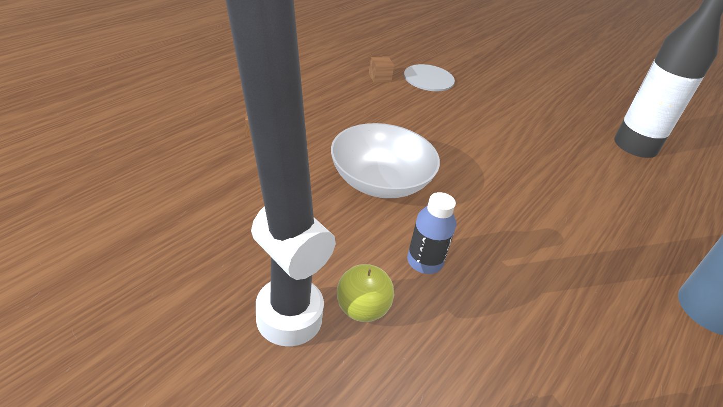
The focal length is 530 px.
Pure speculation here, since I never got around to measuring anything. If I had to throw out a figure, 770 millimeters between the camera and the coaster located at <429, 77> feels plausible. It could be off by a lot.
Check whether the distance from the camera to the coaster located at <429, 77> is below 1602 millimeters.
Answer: yep
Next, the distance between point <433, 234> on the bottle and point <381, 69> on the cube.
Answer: 470 millimeters
